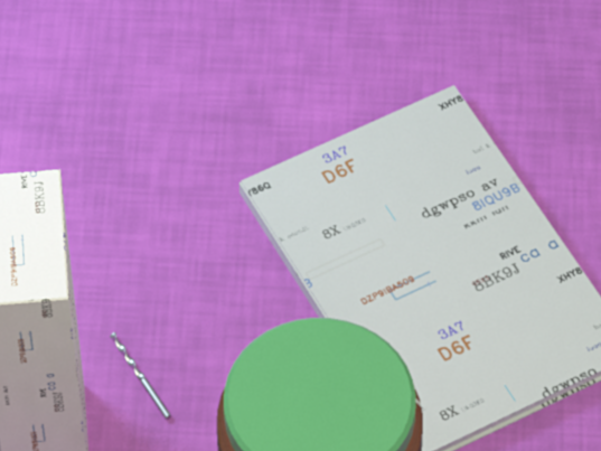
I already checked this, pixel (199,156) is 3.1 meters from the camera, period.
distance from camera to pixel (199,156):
3.1 meters
